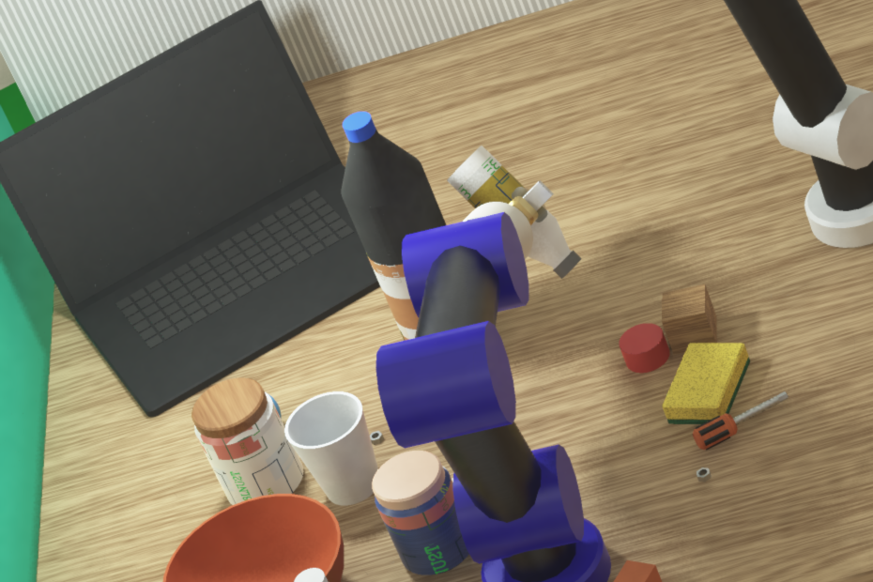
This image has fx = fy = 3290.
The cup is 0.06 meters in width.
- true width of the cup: 0.06 meters
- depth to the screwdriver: 2.68 meters
